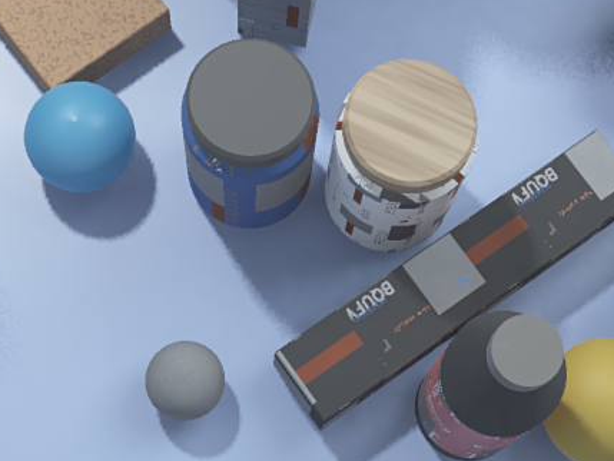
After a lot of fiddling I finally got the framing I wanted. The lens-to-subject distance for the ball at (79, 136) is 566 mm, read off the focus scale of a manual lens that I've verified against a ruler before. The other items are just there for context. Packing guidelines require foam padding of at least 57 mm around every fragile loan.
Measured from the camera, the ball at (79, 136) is 566 mm away.
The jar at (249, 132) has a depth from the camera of 520 mm.
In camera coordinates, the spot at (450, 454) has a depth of 575 mm.
